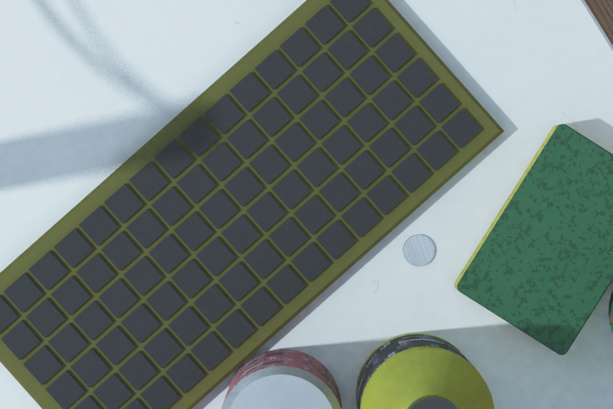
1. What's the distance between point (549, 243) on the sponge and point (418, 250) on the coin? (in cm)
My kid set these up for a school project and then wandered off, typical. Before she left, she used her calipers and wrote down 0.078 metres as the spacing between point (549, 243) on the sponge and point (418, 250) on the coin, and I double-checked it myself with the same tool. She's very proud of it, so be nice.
7.8 cm.
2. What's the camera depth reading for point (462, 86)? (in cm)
Approximately 126.9 cm.
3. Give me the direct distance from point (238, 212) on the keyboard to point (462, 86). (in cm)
Approximately 14.7 cm.
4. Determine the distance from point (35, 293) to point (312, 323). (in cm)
Approximately 16 cm.
